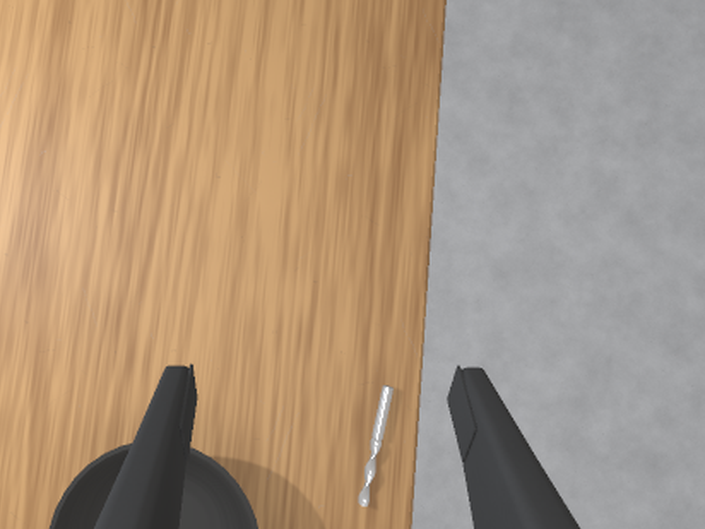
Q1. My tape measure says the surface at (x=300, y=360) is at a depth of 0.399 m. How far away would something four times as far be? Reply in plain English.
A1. Going by the figure you gave, it's 1.596 m.

